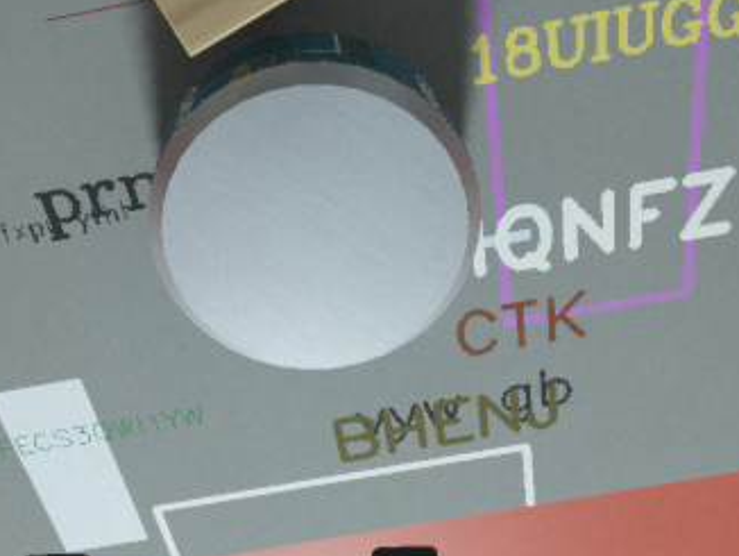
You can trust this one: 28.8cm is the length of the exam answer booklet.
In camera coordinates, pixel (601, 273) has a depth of 27.8cm.
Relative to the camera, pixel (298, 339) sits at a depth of 23.9cm.
